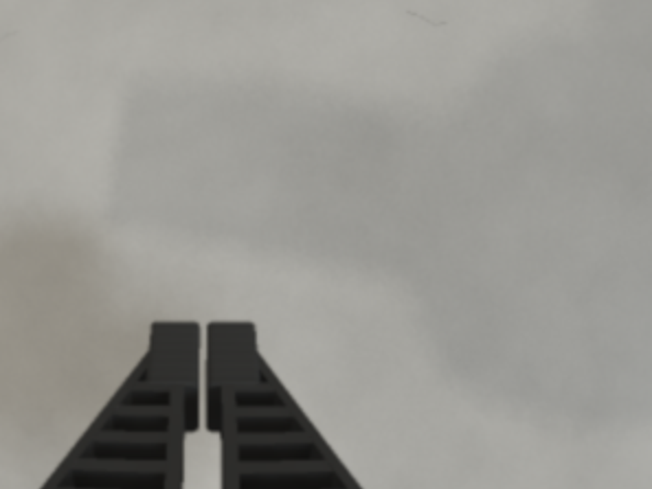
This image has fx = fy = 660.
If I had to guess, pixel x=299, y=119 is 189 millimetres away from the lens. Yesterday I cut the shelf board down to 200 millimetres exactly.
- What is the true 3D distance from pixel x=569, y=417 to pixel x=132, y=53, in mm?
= 145
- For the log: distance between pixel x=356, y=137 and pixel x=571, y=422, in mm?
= 89
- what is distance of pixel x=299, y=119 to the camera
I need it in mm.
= 158
